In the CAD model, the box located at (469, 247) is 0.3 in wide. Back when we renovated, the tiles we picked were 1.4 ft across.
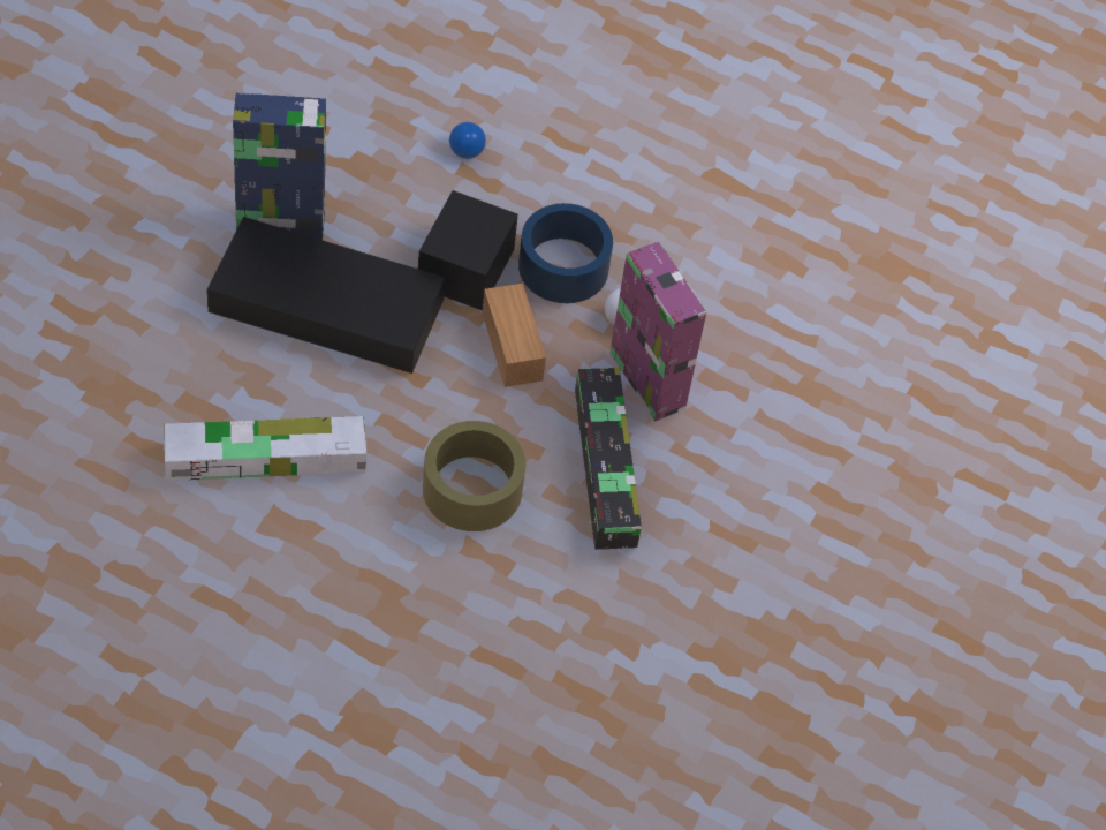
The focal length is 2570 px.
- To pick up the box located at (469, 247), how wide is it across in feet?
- That 0.3 in doesn't fit this picture. I'd estimate 0.3 ft.
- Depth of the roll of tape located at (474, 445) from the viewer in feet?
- 8.4 ft
